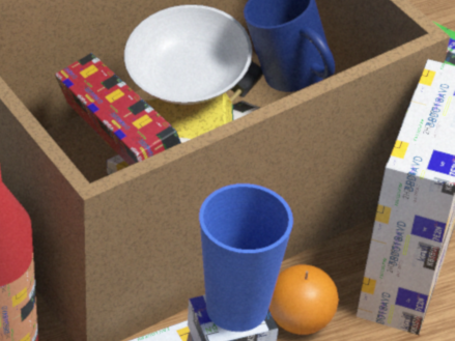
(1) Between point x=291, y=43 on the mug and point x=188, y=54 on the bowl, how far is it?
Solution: ~12 cm.
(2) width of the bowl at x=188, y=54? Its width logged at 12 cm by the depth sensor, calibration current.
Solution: 12 cm.
